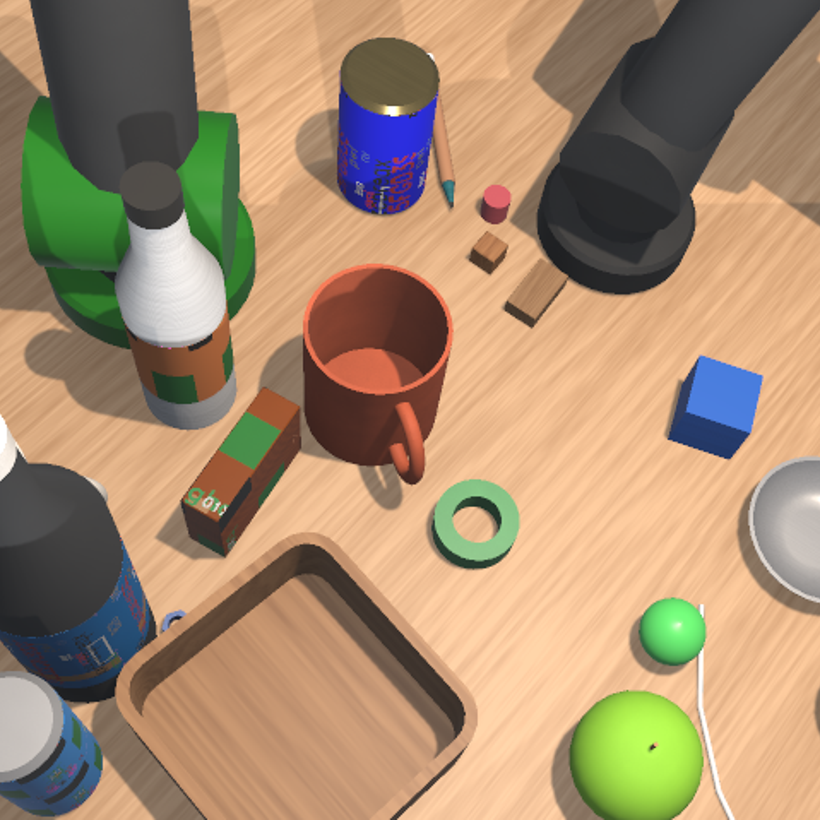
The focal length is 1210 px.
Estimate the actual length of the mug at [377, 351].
0.135 meters.
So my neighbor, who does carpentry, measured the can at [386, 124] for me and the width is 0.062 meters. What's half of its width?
0.031 meters.
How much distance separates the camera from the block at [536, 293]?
0.85 meters.
